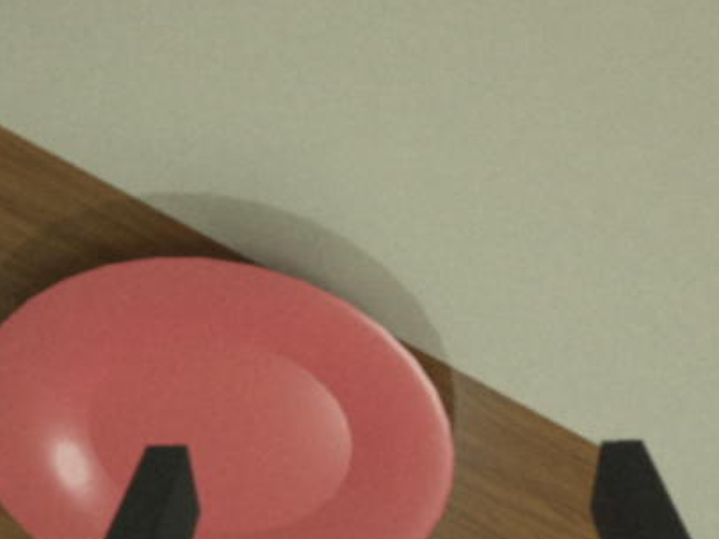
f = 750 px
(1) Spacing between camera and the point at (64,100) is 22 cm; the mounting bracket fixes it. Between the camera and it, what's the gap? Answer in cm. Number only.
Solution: 22
